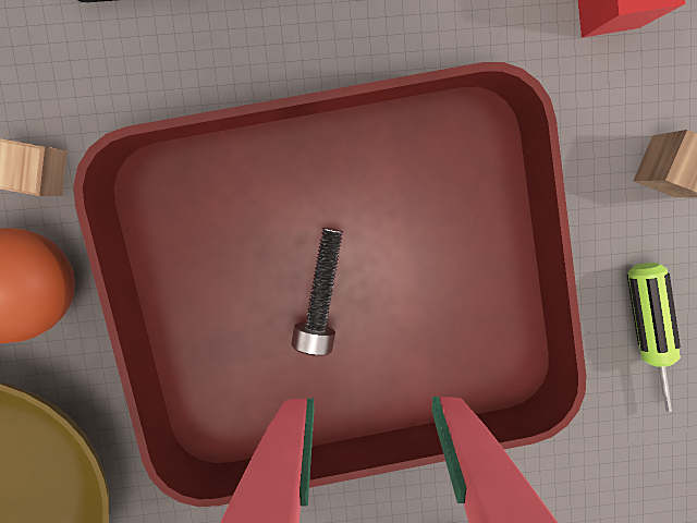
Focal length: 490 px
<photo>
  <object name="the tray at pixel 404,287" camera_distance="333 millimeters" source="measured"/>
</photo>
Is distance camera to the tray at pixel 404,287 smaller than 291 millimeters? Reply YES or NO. NO
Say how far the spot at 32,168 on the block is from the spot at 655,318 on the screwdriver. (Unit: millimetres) 398 millimeters
